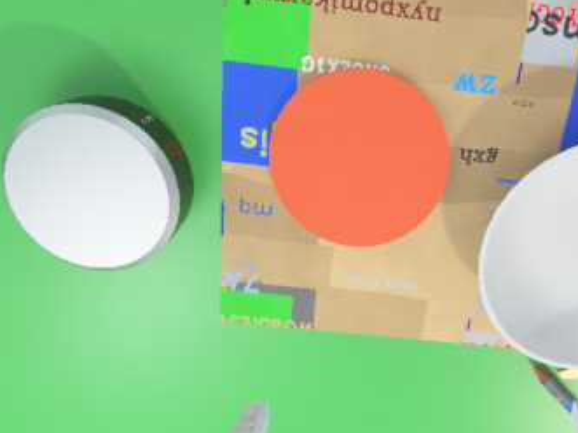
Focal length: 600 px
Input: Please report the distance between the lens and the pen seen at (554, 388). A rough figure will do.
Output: The pen seen at (554, 388) has a depth from the camera of 0.35 m.
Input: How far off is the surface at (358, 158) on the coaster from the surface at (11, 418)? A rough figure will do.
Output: Going straight from the surface at (358, 158) on the coaster to the surface at (11, 418) covers 0.28 m.
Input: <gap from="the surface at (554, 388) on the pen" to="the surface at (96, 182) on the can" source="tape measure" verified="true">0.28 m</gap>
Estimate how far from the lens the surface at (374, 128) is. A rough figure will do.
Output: The surface at (374, 128) is at a depth of 0.31 m.
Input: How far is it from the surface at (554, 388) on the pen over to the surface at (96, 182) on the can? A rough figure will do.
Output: Measured in 3D, the distance from the surface at (554, 388) on the pen to the surface at (96, 182) on the can is 0.28 m.
